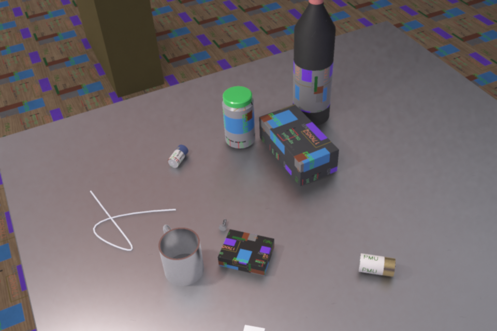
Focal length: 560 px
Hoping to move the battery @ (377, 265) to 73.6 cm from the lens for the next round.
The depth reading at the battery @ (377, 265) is 98.8 cm.
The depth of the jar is 120.1 cm.
